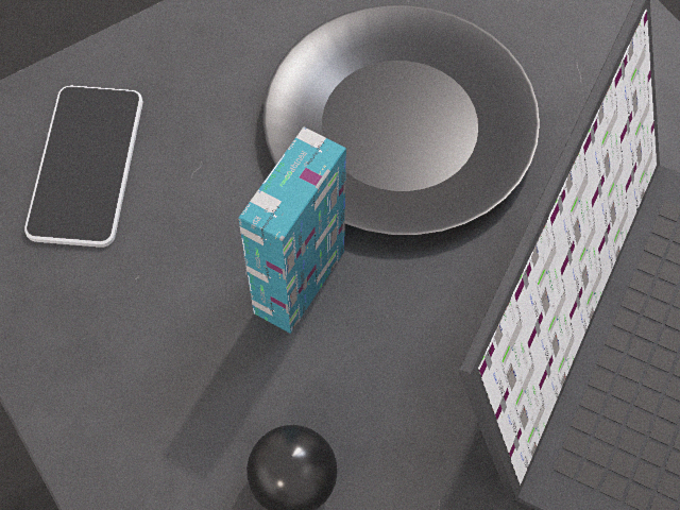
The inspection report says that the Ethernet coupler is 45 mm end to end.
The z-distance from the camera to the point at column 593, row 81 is 1002 mm.
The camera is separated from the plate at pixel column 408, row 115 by 979 mm.
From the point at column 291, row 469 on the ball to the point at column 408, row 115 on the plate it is 361 mm.
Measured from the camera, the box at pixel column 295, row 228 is 756 mm away.
